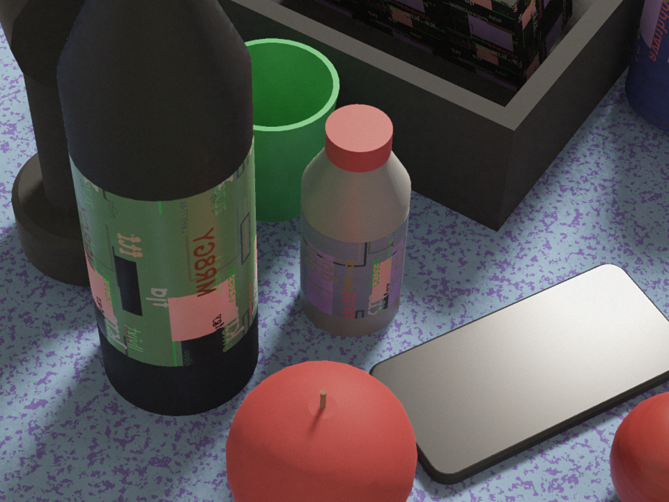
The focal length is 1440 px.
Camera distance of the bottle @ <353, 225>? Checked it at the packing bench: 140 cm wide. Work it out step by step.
140 cm can't be right, so I'll go by the picture.
Real span ≈ 5.0 cm
Edges: (300, 219), (408, 222)
Span in the image = √((408 − 300)² + (222 − 219)²) = 108 px
Depth = focal length × real span ÷ span in the image = 1440 × 5.0 ÷ 108 = 66.7 cm
